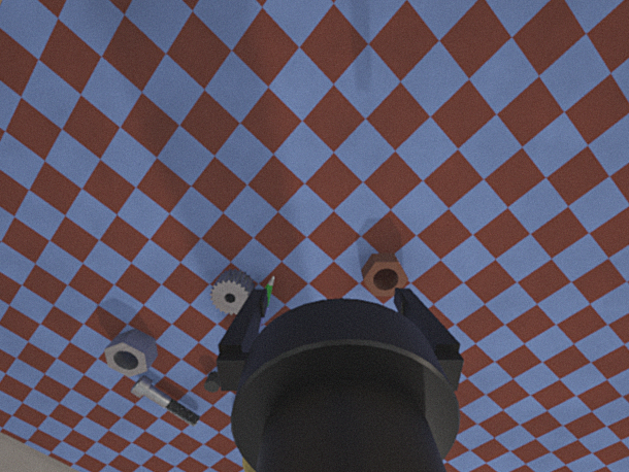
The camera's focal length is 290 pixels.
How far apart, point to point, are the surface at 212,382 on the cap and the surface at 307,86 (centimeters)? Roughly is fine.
29
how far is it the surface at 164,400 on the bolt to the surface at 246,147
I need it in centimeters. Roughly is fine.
28
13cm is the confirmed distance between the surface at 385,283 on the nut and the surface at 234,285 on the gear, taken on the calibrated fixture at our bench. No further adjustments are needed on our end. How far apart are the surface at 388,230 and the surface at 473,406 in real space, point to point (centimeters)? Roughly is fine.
23
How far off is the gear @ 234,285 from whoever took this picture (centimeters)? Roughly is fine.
25
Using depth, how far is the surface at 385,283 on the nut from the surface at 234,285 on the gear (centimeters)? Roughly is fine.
13
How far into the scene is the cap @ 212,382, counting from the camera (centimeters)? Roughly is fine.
30
